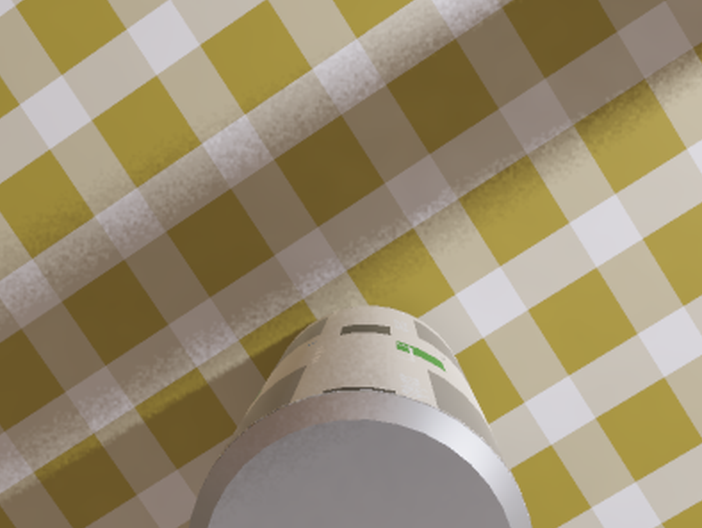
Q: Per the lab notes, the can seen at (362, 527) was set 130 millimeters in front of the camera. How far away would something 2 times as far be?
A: 260 millimeters
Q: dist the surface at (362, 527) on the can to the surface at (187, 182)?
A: 147 millimeters
